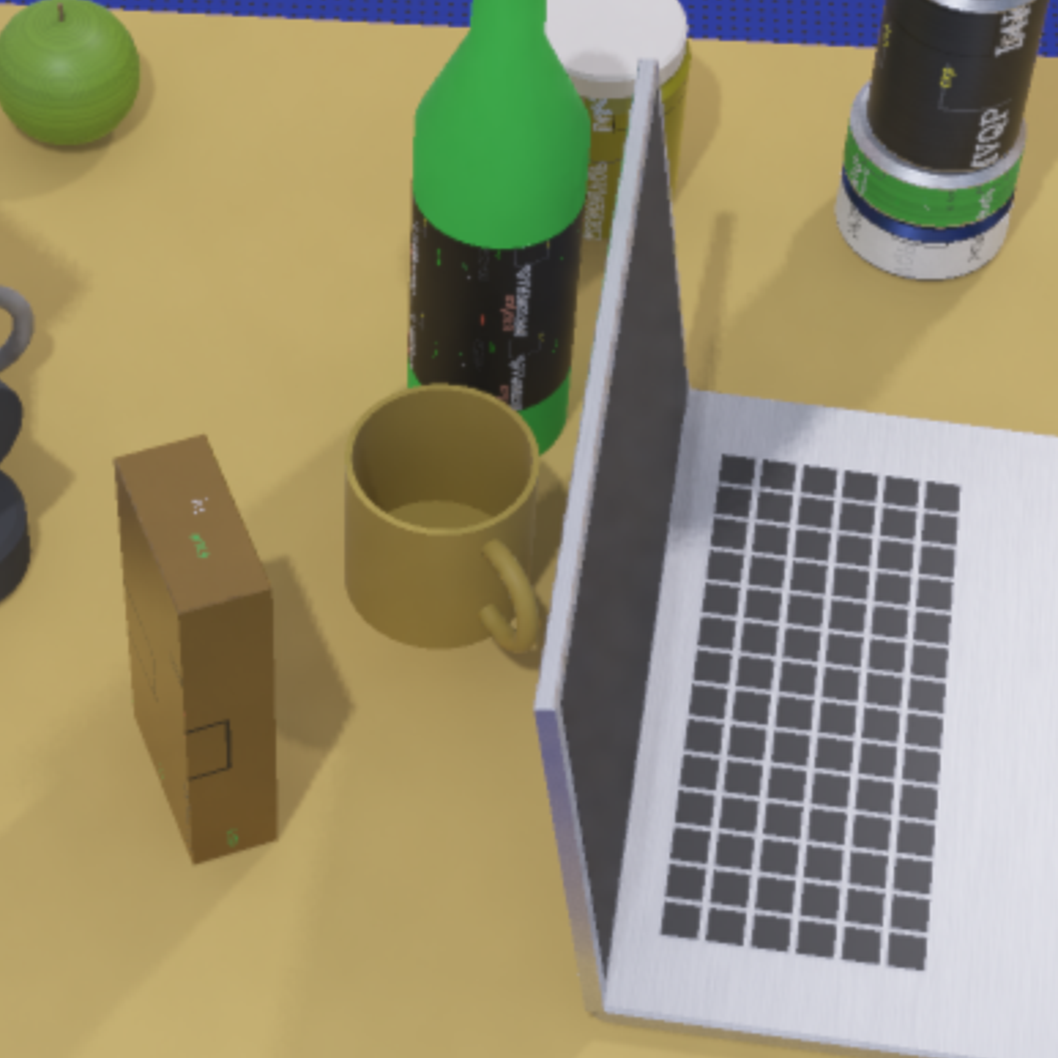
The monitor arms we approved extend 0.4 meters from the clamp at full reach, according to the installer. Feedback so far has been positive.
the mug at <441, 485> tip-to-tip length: 0.1 meters
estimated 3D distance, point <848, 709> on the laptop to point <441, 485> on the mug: 0.2 meters
